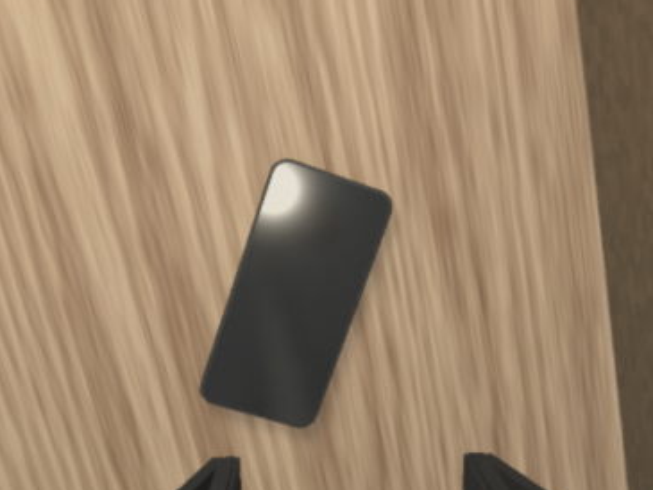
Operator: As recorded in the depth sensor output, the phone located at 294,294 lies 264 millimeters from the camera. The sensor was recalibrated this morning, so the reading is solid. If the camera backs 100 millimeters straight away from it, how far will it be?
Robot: 364 millimeters
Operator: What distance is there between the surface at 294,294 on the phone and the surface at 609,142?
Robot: 869 millimeters
